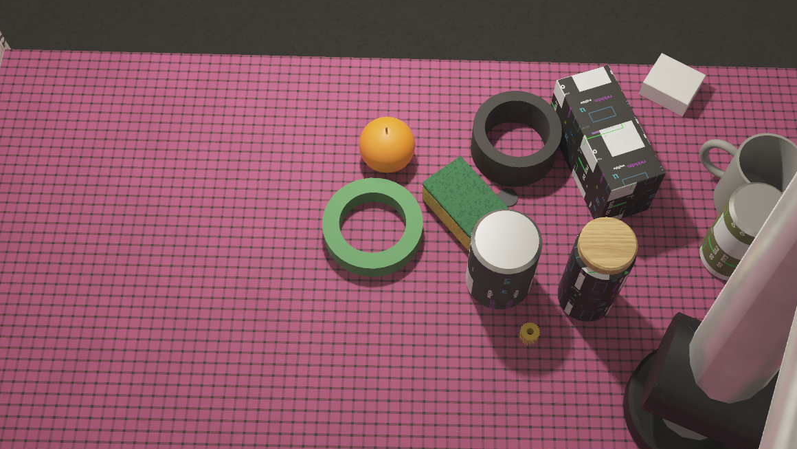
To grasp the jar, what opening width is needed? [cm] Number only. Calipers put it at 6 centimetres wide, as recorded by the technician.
6
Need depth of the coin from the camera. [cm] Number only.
115
